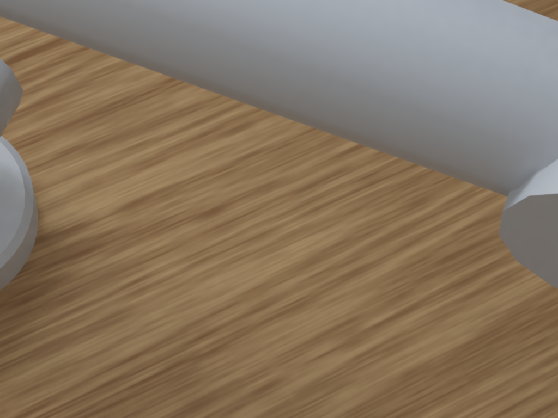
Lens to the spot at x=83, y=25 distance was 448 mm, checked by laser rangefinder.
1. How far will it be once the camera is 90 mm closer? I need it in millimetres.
358 mm
